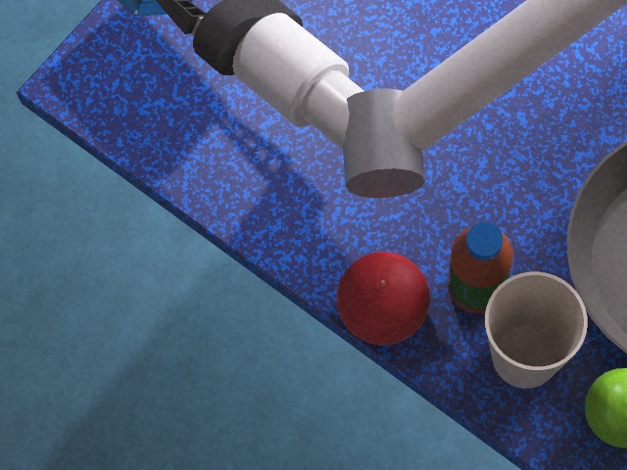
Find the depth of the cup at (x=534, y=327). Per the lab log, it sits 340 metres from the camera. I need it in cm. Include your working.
340 metres can't be right, so I'll go by the picture.
Physical span ≈ 9.1 cm
Edges: (493, 363), (570, 286)
Apparent span = √((570 - 493)² + (363 - 286)²) = 109 px
Focal length ≈ 1590 px
Distance = focal length · physical span / apparent span = 1590 · 9.1 / 109 = 132.7 cm
